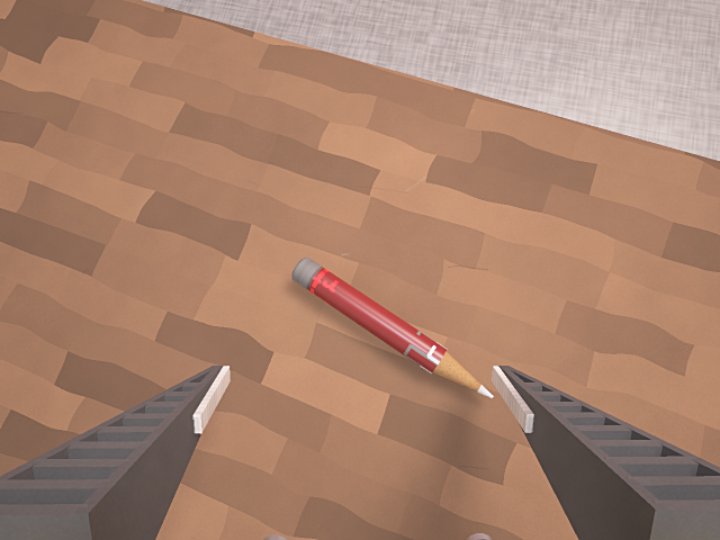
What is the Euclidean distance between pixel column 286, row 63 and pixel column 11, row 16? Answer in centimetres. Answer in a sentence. It comes to 16 cm.
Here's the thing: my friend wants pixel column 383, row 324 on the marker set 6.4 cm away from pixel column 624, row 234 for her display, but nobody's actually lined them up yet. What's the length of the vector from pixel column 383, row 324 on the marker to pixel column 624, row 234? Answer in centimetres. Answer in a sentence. I get 11.4 cm.
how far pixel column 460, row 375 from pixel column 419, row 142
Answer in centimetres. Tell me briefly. About 10.9 cm.
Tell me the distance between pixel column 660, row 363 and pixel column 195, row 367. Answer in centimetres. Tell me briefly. Looks like 19.5 cm.
